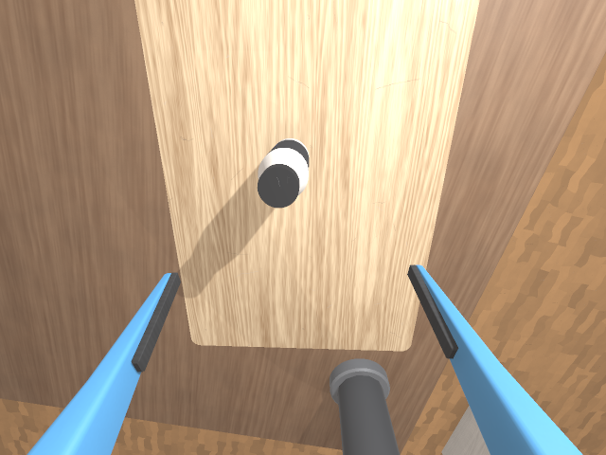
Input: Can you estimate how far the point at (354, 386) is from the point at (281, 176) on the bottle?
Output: 343 mm
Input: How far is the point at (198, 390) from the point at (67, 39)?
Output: 491 mm
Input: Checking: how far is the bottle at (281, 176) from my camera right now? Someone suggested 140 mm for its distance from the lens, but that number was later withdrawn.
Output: 207 mm
